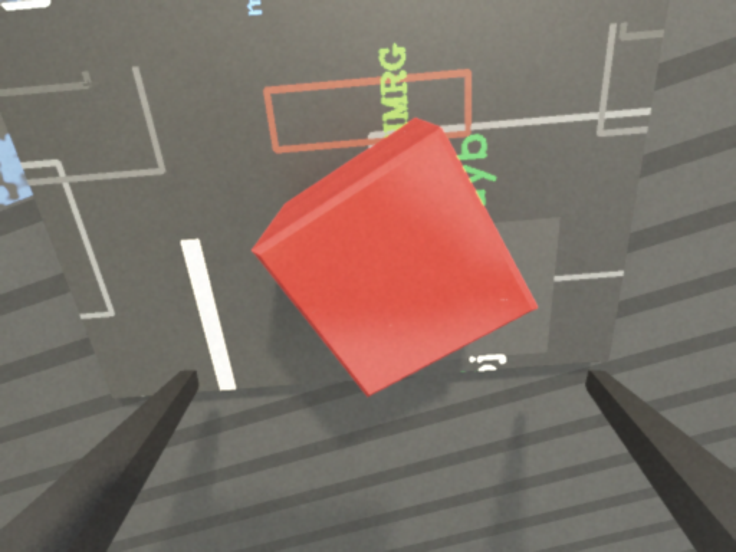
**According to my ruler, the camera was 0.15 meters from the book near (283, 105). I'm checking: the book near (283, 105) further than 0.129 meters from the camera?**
yes

